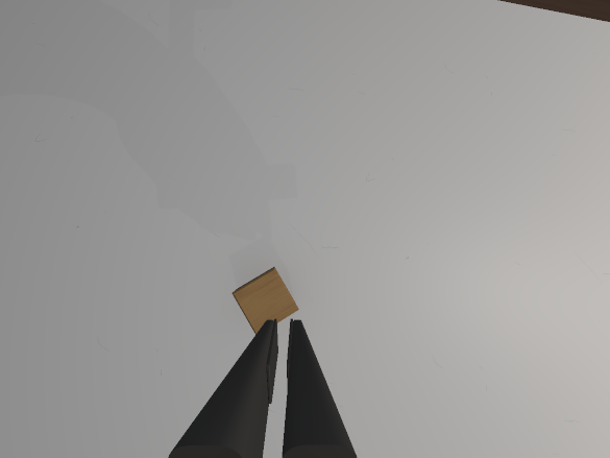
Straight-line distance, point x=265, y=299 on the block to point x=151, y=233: 0.09 meters.
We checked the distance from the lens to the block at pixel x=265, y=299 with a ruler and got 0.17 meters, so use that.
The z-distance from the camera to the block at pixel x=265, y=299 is 0.17 meters.
